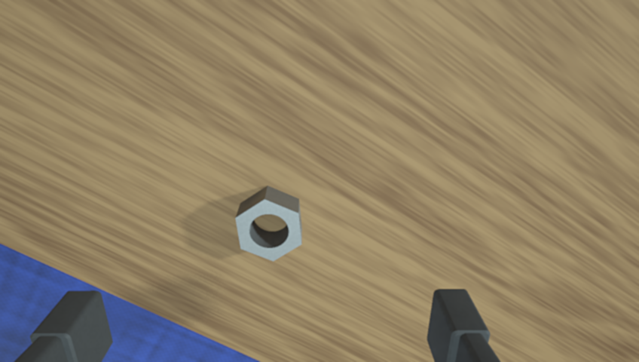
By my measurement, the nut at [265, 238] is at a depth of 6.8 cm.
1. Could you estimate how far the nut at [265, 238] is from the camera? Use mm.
68 mm
